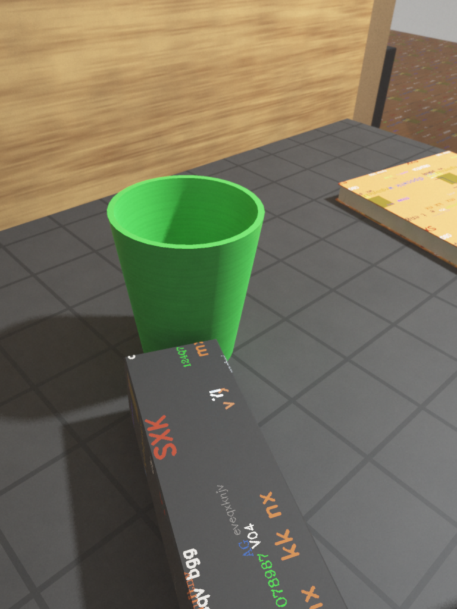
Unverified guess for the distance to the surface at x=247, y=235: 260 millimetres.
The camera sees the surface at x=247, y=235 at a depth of 238 millimetres.
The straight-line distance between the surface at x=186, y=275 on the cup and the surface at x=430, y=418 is 147 millimetres.
